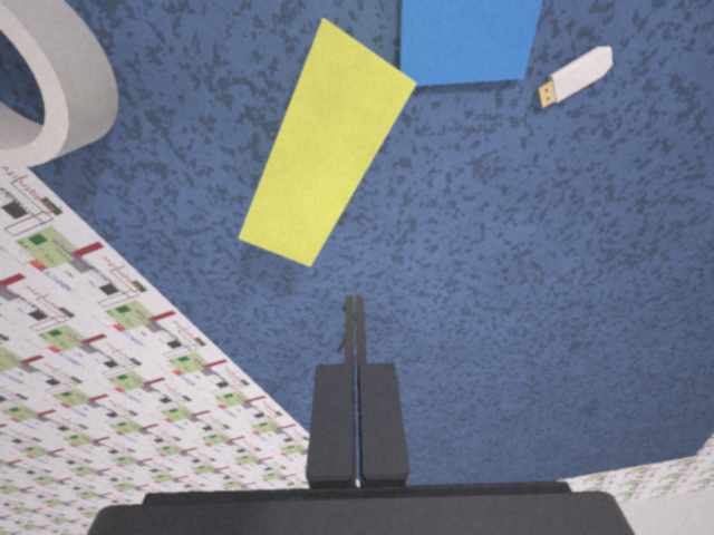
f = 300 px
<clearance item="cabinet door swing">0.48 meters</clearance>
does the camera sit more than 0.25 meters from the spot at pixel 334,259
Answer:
Yes.
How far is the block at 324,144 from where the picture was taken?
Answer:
0.17 meters.
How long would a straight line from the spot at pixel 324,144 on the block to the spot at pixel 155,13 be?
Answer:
0.13 meters.
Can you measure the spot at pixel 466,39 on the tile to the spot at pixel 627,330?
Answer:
0.41 meters.
